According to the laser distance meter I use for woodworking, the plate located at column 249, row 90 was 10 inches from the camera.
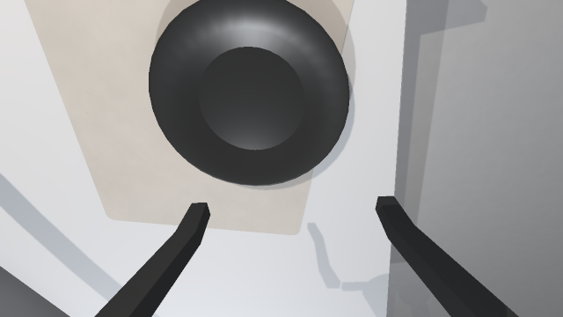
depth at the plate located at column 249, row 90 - 10 inches.
